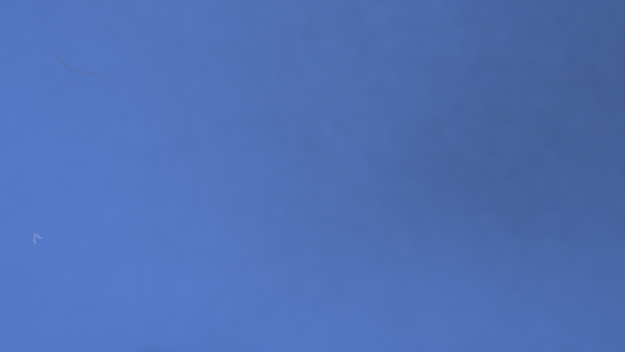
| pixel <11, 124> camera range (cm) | 17 |
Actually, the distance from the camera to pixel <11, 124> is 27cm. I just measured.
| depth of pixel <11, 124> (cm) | 27 |
